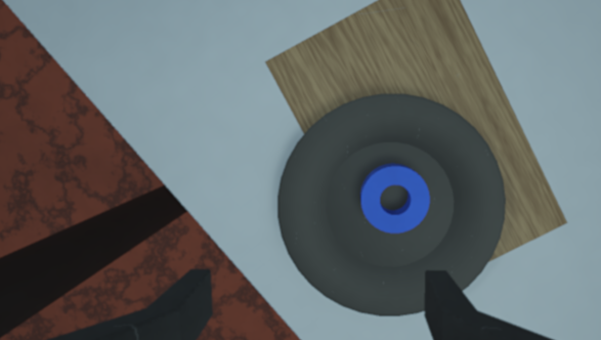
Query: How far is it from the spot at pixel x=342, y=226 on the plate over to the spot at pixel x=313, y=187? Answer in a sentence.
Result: The spot at pixel x=342, y=226 on the plate and the spot at pixel x=313, y=187 are 5.3 cm apart.
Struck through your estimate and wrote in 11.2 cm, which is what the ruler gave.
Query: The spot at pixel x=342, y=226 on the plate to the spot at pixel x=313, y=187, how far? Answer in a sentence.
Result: The segment joining the spot at pixel x=342, y=226 on the plate and the spot at pixel x=313, y=187 has a length of 11.2 cm.
